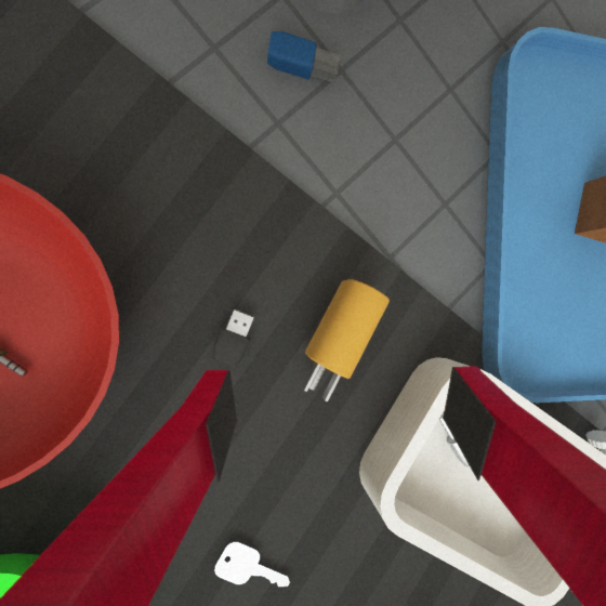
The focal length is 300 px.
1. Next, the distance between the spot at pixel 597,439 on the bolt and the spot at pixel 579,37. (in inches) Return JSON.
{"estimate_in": 10.7}
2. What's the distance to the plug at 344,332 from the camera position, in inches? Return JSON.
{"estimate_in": 6.1}
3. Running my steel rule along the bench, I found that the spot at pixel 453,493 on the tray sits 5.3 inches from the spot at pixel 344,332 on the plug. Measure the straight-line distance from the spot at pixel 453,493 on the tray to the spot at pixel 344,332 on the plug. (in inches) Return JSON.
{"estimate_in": 5.3}
